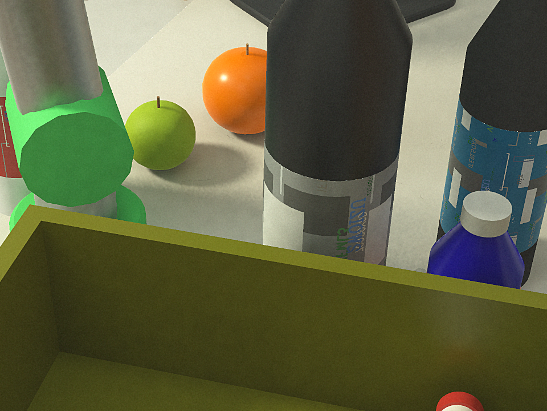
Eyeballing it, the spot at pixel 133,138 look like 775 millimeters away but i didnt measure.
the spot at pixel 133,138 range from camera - 876 millimeters
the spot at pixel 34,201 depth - 810 millimeters
